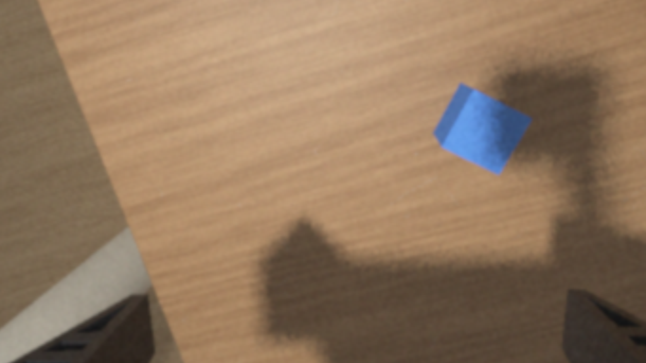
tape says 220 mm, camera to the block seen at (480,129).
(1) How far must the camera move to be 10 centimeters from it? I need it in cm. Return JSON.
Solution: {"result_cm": 12}
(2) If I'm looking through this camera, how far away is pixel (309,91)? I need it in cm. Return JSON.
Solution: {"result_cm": 25.5}
